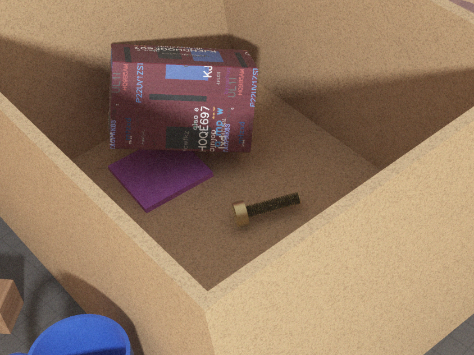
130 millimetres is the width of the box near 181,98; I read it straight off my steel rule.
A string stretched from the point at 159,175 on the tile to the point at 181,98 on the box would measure 86 millimetres.
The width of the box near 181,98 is 130 millimetres.
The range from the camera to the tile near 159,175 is 913 millimetres.
